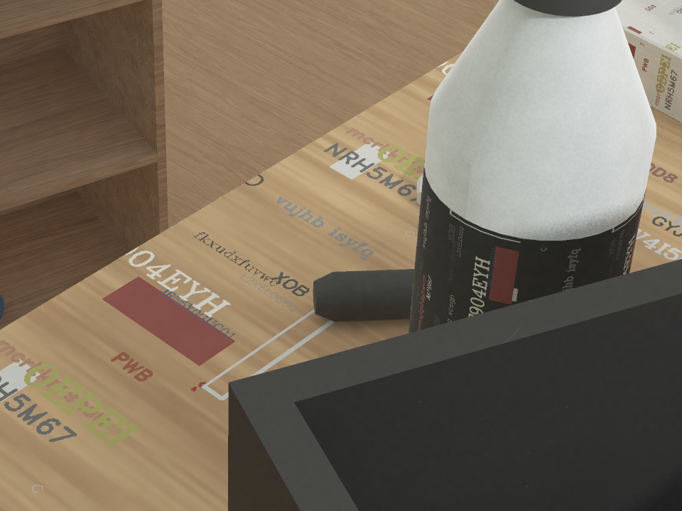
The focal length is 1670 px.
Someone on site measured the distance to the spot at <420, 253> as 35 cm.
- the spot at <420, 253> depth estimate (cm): 35
